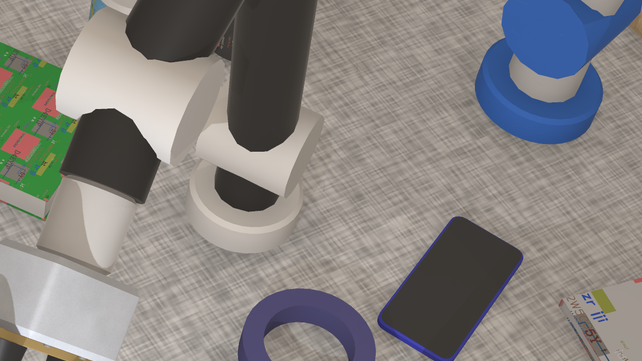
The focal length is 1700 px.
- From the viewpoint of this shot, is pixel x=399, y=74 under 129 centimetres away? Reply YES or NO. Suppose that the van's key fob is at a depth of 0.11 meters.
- NO
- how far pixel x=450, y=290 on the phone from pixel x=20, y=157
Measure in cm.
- about 39 centimetres
